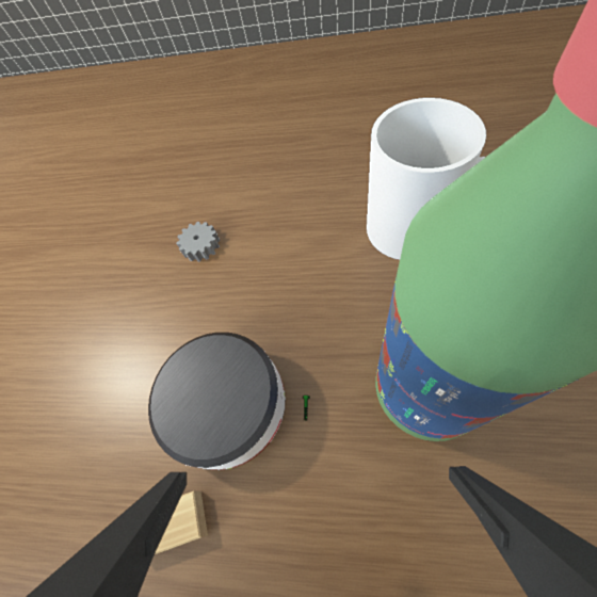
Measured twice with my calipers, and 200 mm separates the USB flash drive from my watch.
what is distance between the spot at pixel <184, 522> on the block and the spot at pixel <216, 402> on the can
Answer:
As the crow flies, the spot at pixel <184, 522> on the block to the spot at pixel <216, 402> on the can is 71 mm.
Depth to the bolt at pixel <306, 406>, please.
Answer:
The range from the camera to the bolt at pixel <306, 406> is 242 mm.
